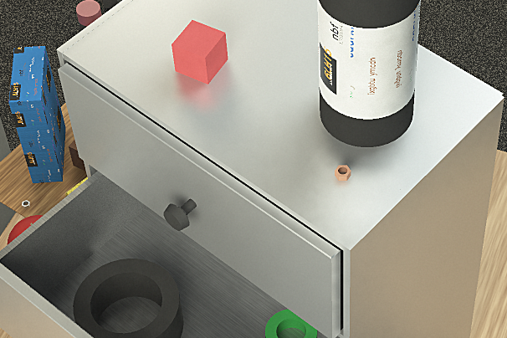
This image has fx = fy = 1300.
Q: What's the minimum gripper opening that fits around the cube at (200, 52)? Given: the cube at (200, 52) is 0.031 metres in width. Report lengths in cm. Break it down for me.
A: Real span = 3.1 cm (as stated)
There's nothing to calculate: the width is 3.1 cm.
